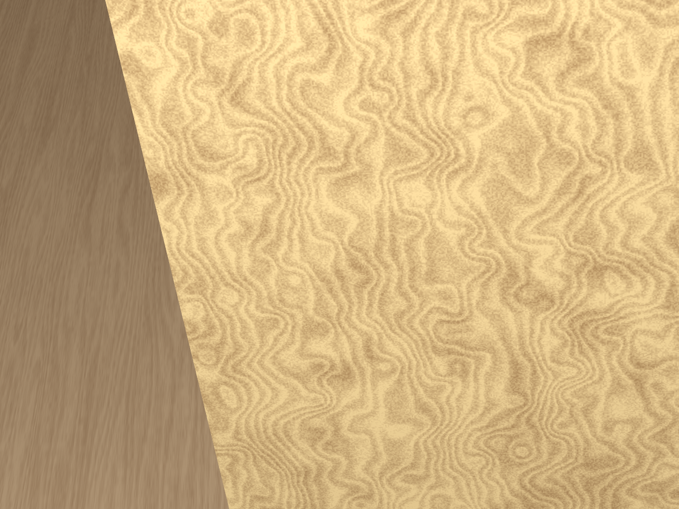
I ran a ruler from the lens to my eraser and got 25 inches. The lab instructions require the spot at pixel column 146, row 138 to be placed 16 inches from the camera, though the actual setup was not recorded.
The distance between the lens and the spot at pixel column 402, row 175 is 12 inches.
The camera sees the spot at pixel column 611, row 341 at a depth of 13 inches.
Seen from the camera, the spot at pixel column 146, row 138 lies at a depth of 12 inches.
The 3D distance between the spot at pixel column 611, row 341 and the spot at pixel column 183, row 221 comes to 5 inches.
